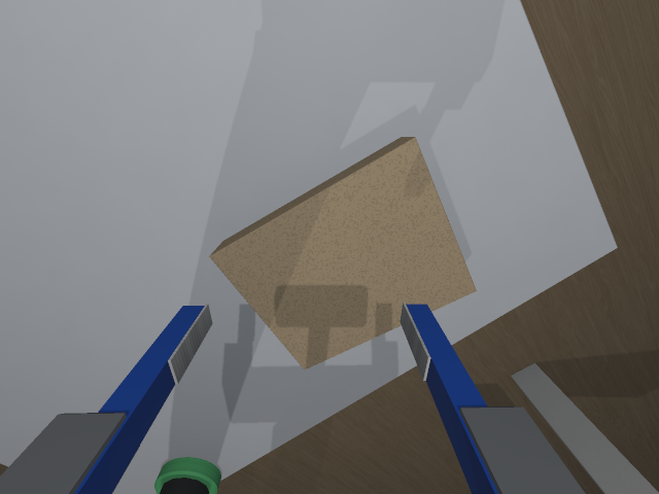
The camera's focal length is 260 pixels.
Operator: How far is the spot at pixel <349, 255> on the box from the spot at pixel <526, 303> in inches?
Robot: ~54.2 inches
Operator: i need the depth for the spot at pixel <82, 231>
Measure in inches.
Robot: 9.8 inches from the camera.
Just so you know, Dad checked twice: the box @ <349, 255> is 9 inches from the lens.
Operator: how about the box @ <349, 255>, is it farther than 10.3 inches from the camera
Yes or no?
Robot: no
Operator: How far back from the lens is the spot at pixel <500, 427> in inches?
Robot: That's 3.3 inches.
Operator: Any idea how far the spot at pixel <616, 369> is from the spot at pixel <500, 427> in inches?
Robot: Straight line: 83.1 inches.
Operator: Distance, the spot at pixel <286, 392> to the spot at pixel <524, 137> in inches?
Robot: It comes to 15.1 inches.
